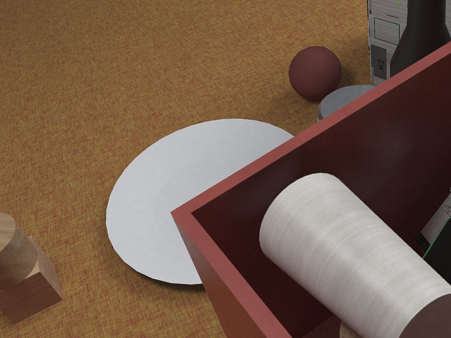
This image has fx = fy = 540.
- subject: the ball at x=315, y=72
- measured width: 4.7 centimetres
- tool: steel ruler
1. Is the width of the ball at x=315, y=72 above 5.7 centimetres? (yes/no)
no
